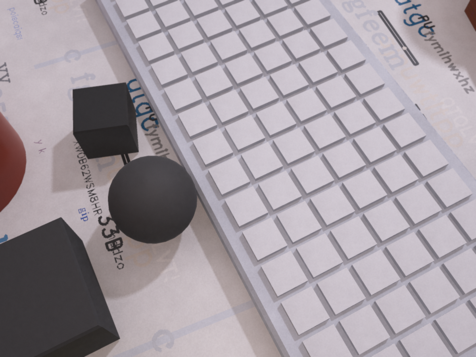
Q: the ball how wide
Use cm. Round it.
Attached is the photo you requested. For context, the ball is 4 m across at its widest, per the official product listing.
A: 4 m can't be right. It looks like about 4 cm.
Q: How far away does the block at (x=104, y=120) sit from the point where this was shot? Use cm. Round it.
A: 25 cm.
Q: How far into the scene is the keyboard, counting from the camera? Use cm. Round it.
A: 25 cm.
